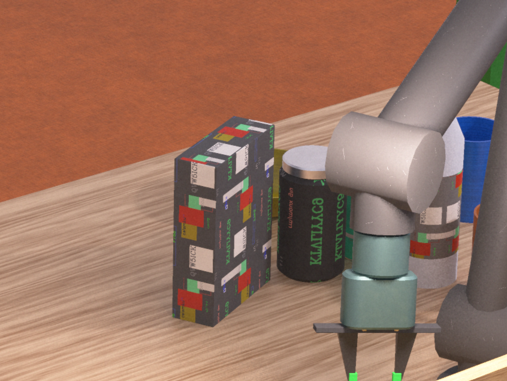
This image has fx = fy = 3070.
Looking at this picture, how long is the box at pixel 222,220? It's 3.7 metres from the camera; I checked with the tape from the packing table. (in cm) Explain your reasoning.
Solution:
Depth = 370.0 cm, as given
Opposite edges: (219, 322), (225, 122)
Span in pixels = sqrt((225 - 219)^2 + (322 - 122)^2) = 200 px
Actual span = depth * span in pixels / focal length = 370.0 * 200 / 3070 = 24.1 cm
